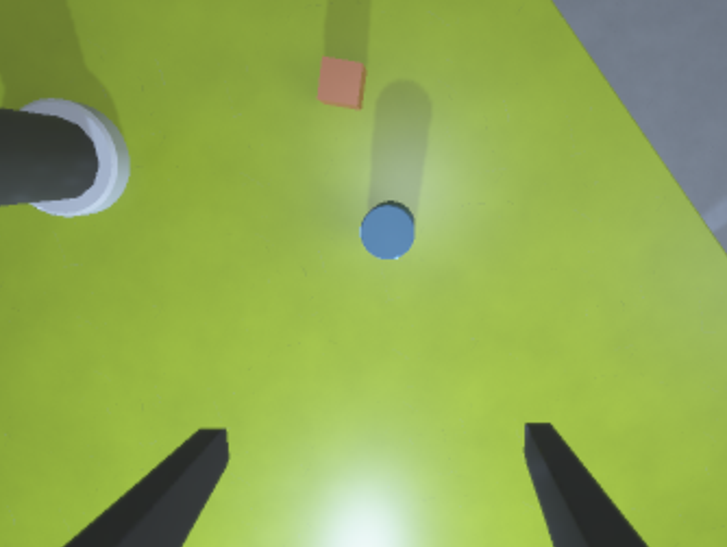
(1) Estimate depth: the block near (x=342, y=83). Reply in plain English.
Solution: The scene depth at the block near (x=342, y=83) is 14.6 in.
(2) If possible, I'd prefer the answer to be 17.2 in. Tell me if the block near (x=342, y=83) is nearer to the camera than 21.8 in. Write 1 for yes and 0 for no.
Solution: 1
